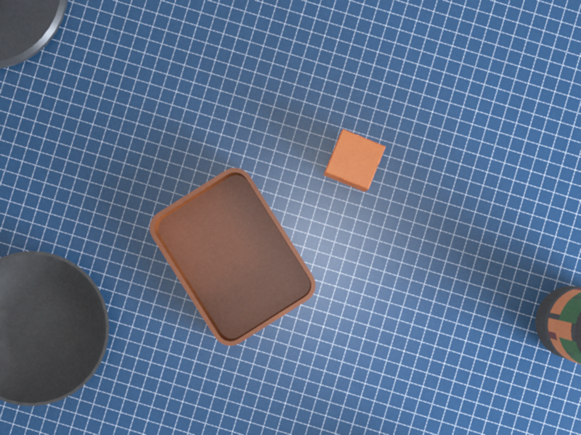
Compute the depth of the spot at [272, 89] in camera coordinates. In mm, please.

1119 millimeters

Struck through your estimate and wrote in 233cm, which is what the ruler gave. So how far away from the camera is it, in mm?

2330 millimeters

